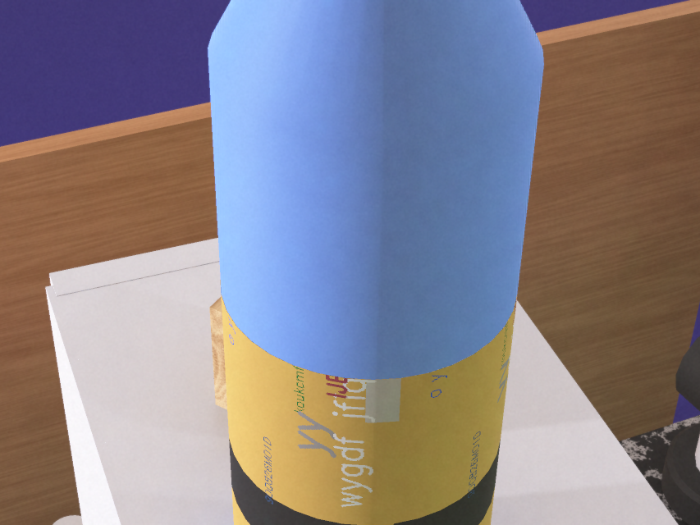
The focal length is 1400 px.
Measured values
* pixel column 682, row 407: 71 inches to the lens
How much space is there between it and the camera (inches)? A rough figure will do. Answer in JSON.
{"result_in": 71}
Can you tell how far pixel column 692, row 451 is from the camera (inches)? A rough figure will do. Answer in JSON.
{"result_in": 38}
